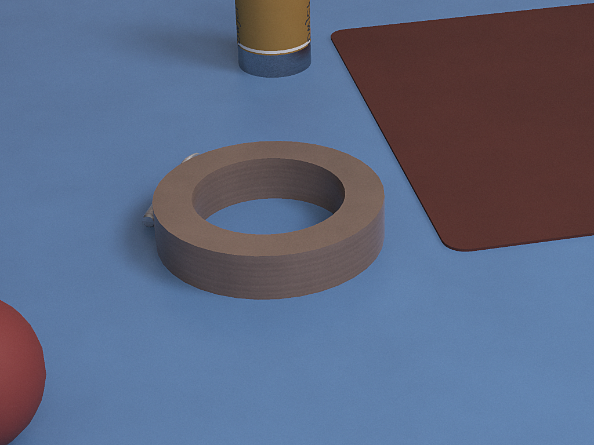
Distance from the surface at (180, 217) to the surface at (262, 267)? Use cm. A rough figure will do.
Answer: approximately 5 cm
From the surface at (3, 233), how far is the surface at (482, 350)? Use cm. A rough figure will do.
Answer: approximately 26 cm
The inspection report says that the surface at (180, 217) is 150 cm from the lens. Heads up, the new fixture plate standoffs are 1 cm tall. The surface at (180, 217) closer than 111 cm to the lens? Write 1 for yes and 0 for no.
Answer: 0
